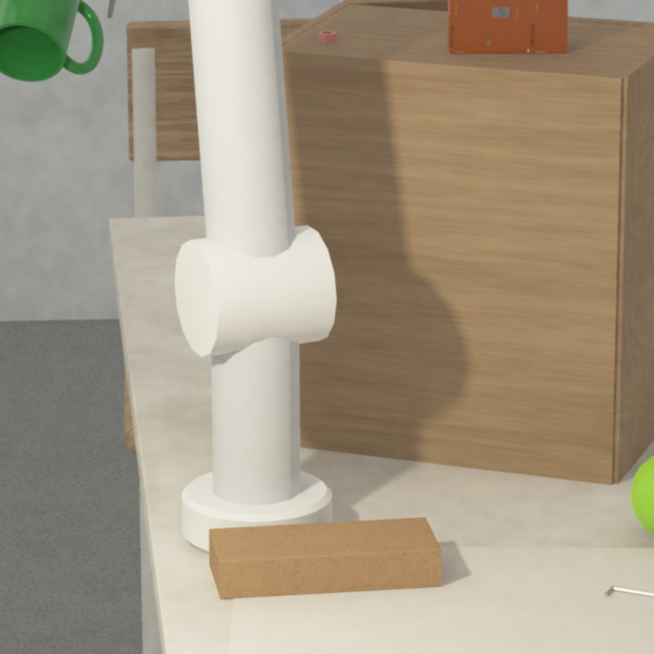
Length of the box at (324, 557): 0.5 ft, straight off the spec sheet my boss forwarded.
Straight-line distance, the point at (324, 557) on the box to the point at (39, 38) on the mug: 1.9 ft.
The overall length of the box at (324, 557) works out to 0.5 ft.
